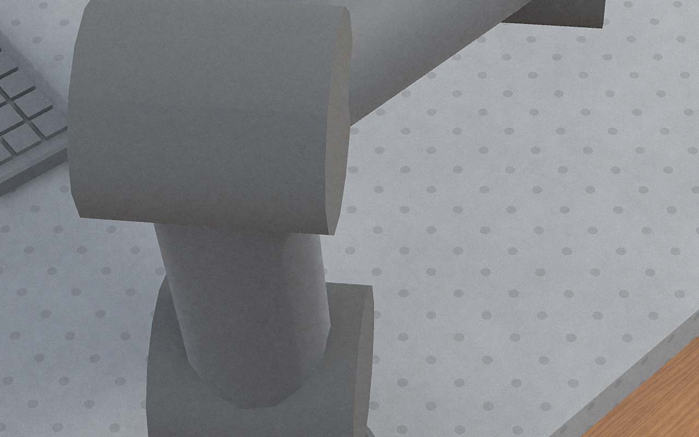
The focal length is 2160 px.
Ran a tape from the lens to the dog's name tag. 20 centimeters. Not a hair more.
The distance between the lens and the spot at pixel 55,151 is 120 centimeters.
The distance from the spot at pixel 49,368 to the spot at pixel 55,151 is 14 centimeters.
